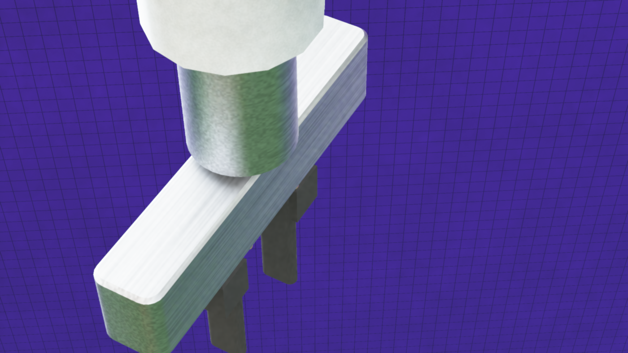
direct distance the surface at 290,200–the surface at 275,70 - 98 millimeters
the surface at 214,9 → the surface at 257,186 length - 93 millimeters
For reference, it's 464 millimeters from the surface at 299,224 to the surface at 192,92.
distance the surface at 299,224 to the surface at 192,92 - 464 millimeters
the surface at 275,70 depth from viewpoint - 394 millimeters
